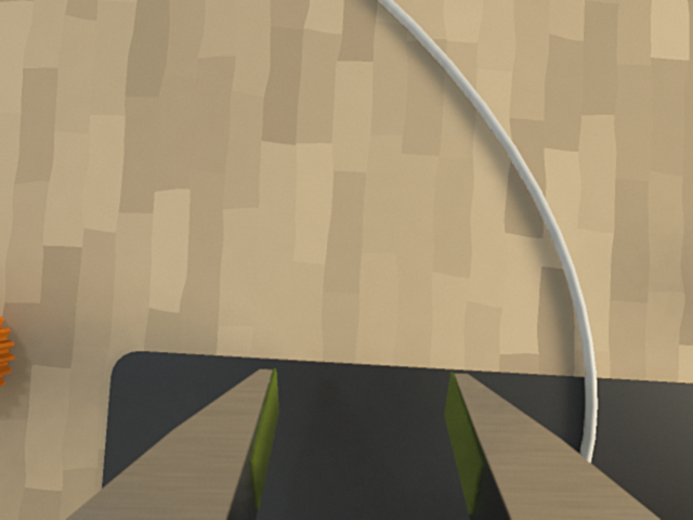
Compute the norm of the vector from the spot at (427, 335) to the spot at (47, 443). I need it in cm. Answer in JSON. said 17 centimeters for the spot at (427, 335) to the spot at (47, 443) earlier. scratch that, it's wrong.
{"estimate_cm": 13}
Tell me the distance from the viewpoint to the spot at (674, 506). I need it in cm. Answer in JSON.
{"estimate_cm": 14}
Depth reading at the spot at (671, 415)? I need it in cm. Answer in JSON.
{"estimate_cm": 14}
